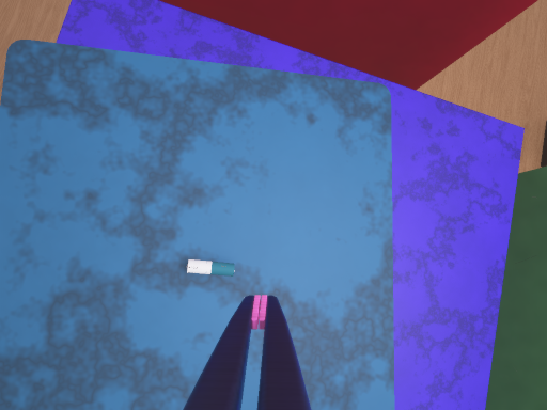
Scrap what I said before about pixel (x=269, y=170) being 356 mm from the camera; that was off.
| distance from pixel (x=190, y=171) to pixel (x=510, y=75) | 1491 mm |
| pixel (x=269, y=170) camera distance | 484 mm |
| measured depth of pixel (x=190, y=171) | 464 mm |
